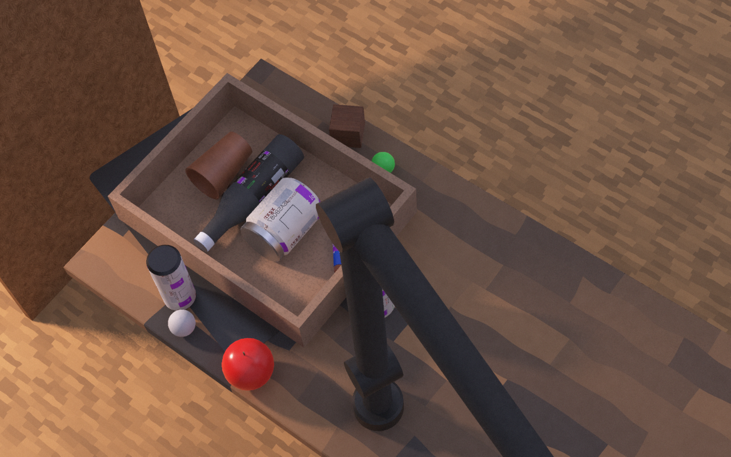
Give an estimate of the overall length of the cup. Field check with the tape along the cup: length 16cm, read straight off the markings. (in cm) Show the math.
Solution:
Real span = 16.0 cm, as given
There's nothing to calculate: the length is 16.0 cm.
